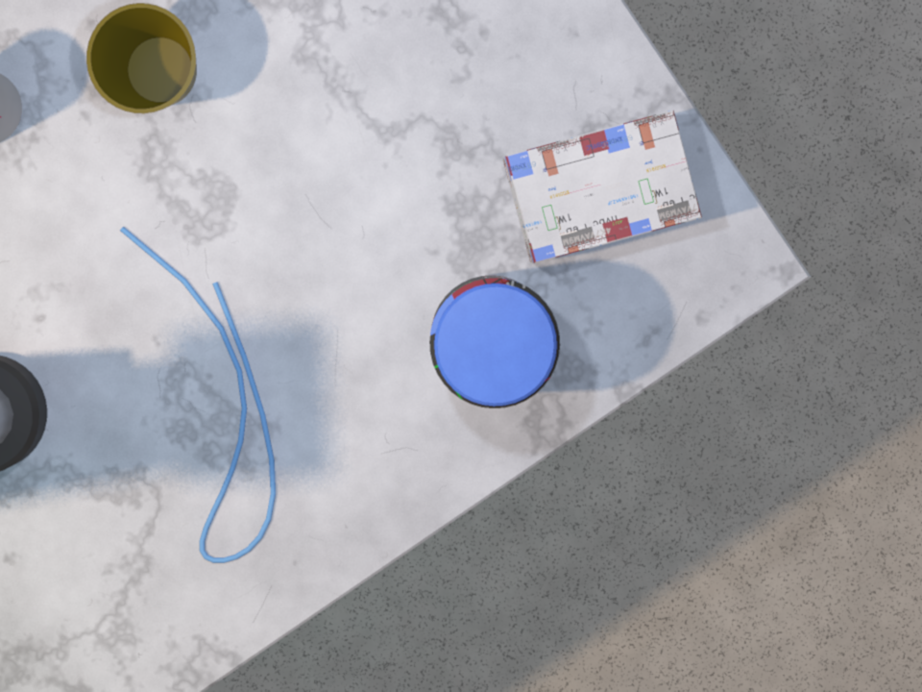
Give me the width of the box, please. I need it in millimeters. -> 74 millimetres.
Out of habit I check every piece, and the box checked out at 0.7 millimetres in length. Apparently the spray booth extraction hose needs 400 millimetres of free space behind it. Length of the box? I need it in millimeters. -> About 119 millimetres, going by the photo. Is 0.7 millimetres a typo?
